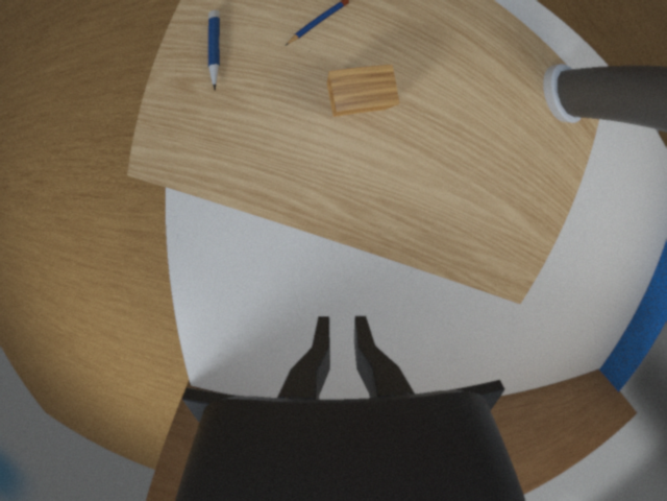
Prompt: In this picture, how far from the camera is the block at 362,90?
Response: About 20.6 cm

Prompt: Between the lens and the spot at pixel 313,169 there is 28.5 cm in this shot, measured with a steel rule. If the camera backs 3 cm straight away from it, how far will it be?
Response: 31.5 cm

